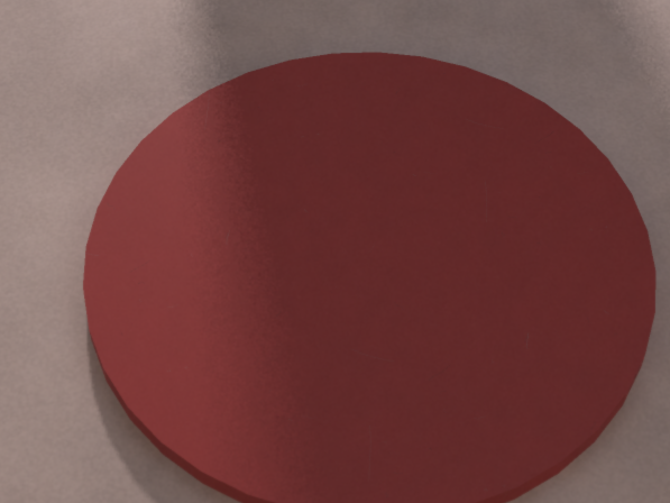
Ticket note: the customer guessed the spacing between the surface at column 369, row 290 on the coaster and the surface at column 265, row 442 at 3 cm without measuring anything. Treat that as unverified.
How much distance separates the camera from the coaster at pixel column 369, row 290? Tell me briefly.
I'd estimate 25 cm.
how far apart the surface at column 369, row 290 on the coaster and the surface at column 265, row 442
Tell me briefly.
About 3.3 cm, straight-line.
